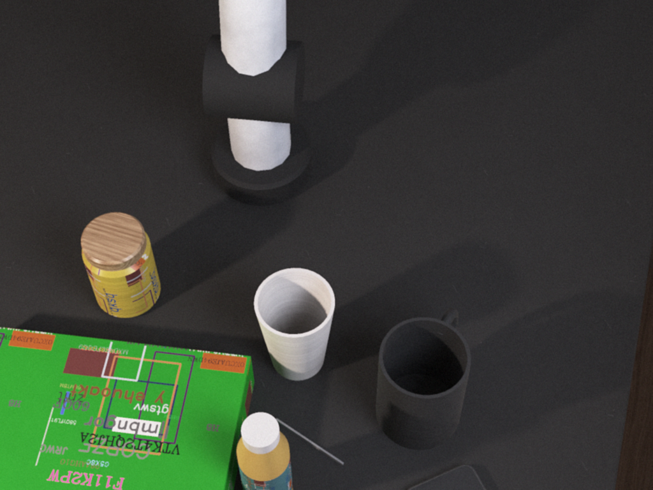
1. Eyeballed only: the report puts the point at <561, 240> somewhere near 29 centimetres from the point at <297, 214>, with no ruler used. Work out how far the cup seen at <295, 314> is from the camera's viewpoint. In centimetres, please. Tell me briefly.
The camera is 106.4 centimetres from the cup seen at <295, 314>.
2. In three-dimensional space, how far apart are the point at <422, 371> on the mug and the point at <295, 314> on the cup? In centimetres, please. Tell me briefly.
That's roughly 12.9 centimetres.
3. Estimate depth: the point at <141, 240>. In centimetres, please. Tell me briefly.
Around 103.9 centimetres.
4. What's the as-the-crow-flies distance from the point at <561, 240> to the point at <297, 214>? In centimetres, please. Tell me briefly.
About 27 centimetres apart.
